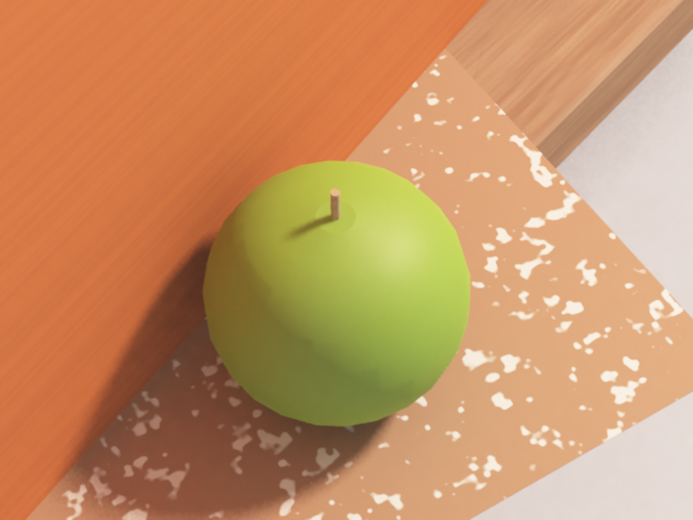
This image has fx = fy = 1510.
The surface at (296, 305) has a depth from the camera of 392 millimetres.
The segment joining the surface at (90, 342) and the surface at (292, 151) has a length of 94 millimetres.
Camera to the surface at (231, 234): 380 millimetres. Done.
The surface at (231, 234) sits 380 millimetres from the camera.
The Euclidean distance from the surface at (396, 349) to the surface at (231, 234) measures 51 millimetres.
